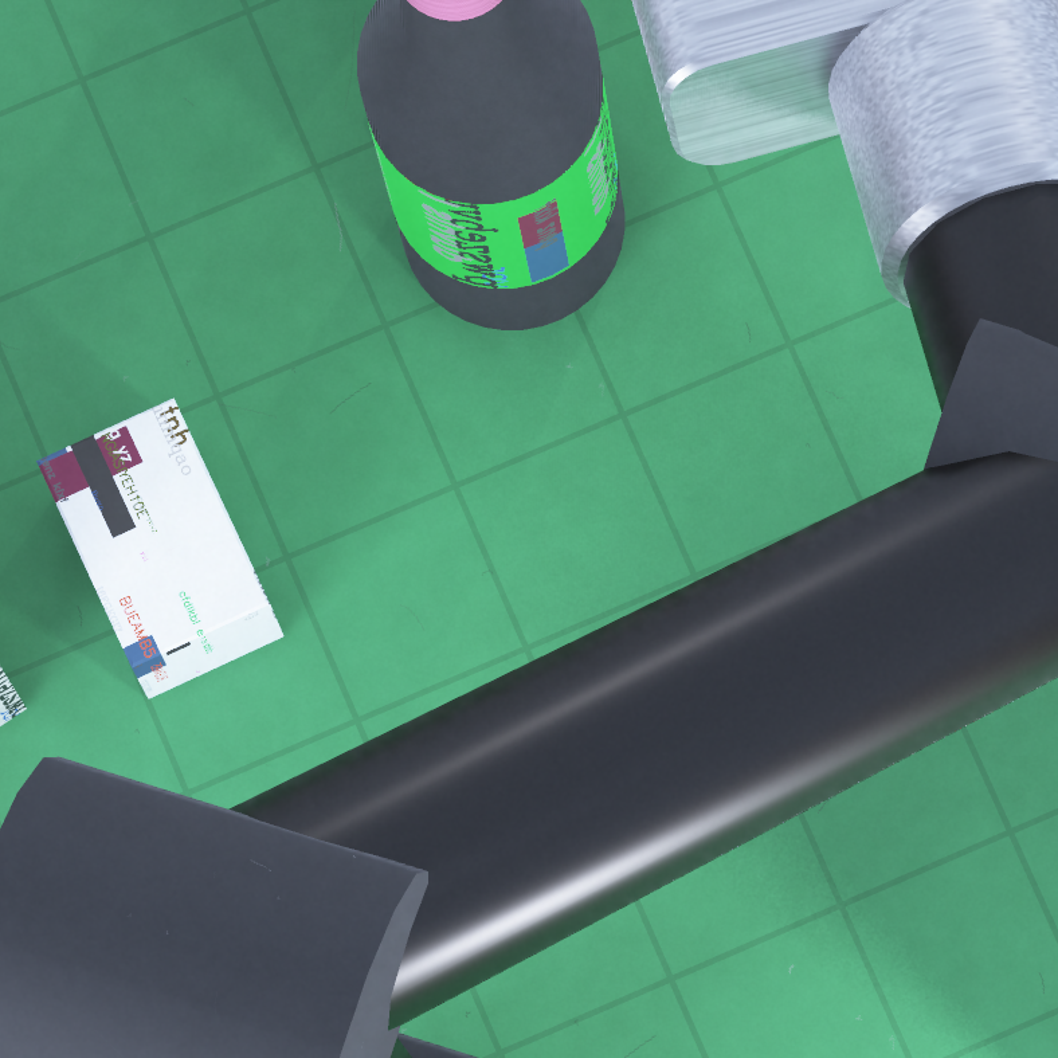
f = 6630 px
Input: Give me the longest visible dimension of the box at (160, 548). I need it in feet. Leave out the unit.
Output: 0.2
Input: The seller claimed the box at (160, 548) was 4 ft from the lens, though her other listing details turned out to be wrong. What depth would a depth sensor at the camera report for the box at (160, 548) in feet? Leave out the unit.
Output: 5.6
